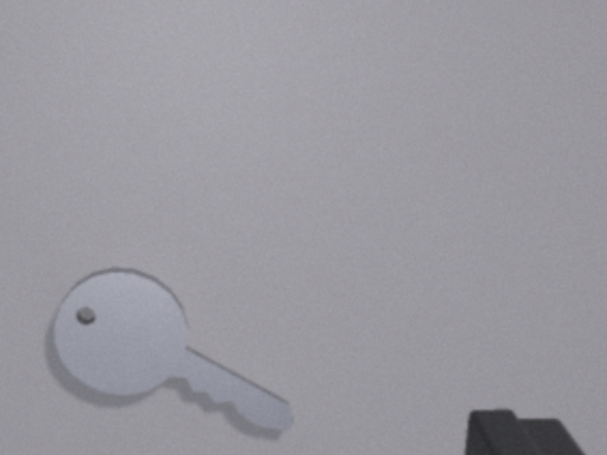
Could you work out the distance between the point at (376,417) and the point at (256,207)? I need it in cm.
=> 5.4
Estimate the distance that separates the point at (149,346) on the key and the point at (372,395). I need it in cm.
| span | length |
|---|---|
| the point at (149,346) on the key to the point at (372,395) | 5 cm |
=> 5
